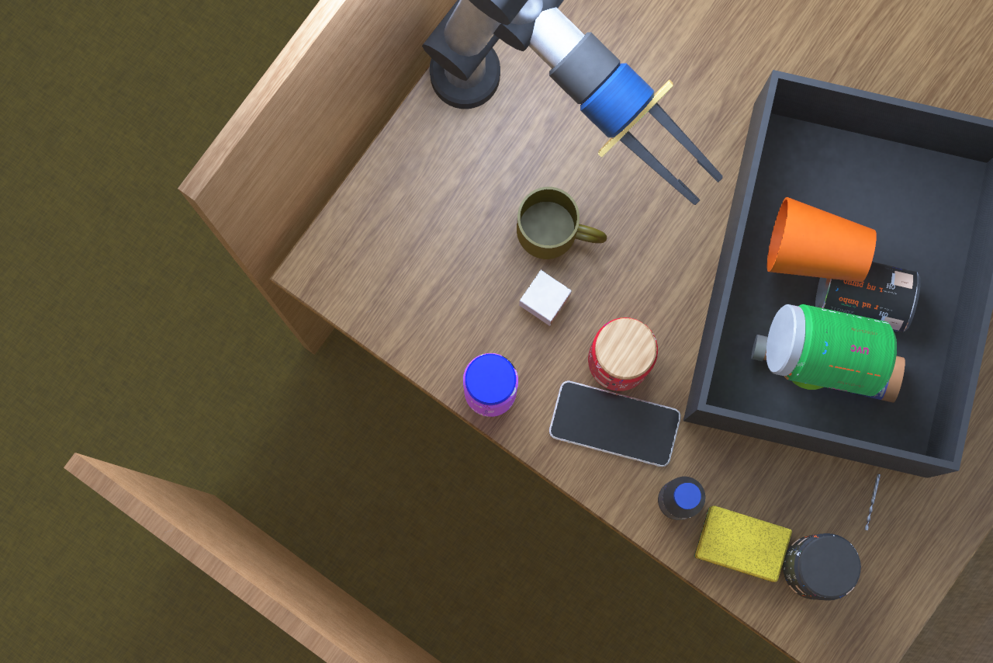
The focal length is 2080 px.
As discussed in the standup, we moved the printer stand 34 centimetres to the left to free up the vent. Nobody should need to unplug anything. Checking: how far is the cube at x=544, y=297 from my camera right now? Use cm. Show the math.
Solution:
Real size ≈ 4.5 cm
Edge pixels: (529, 287), (561, 308)
Apparent size = sqrt((561 - 529)^2 + (308 - 287)^2) = 38 px
Distance = focal length * real size / apparent size = 2080 * 4.5 / 38 = 246.3 cm
